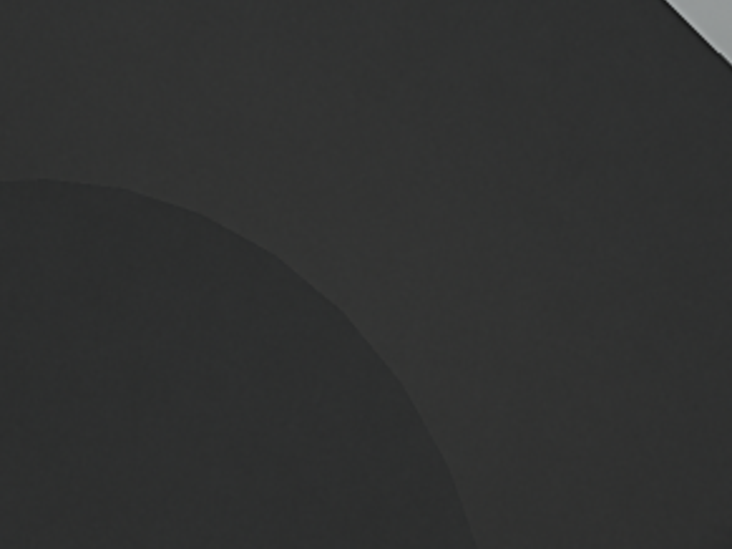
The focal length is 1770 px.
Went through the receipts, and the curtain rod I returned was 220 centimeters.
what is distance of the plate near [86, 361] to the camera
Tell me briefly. The camera is 16.5 centimeters from the plate near [86, 361].
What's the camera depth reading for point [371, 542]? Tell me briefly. Roughly 15.4 centimeters from the viewpoint.
